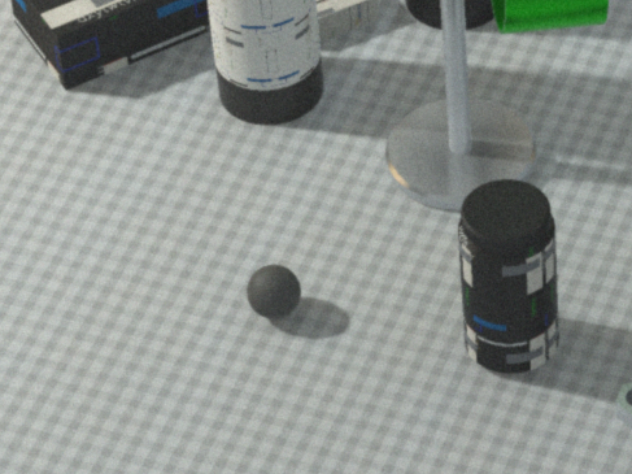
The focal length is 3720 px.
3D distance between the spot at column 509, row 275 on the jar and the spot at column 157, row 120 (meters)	0.44
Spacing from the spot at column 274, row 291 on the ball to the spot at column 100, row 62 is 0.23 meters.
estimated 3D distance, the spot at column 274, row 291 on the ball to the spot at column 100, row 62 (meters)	0.23
